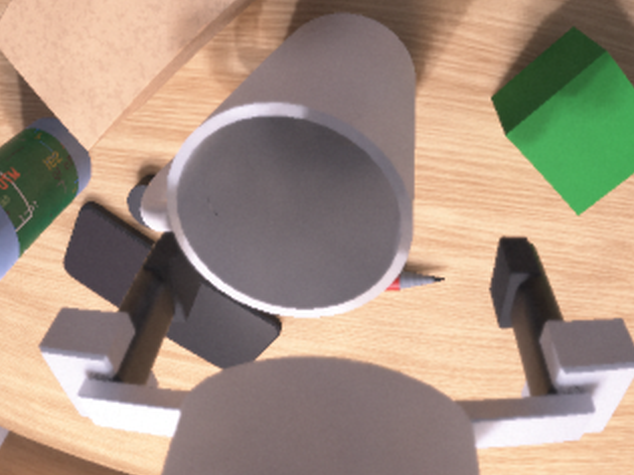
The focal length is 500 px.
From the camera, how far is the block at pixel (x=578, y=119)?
164 millimetres.
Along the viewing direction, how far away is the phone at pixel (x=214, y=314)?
312 millimetres.
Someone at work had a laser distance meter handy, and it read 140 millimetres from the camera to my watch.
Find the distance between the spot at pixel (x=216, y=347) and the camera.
331 millimetres.
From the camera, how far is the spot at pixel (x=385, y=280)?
132 millimetres.
